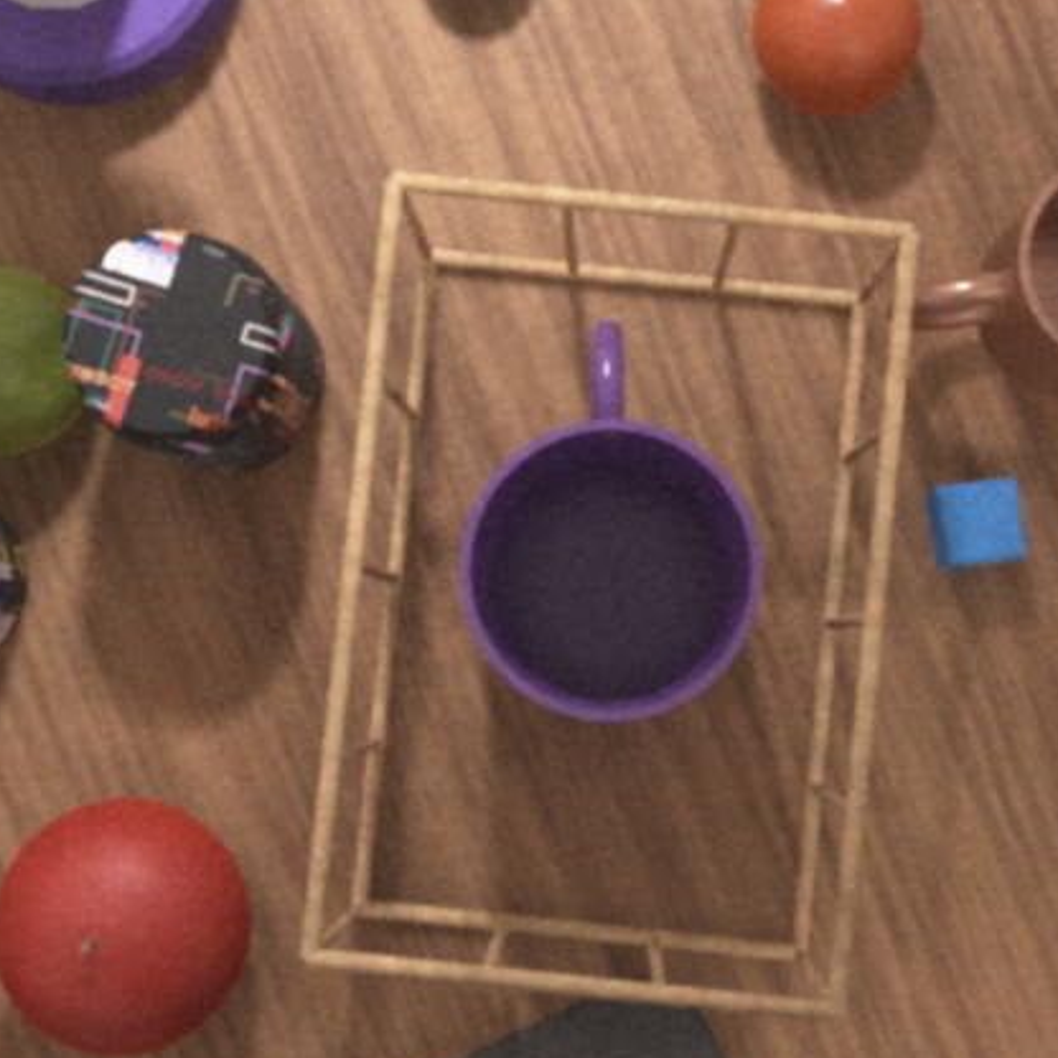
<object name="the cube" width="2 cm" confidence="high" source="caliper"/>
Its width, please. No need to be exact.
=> 2 cm
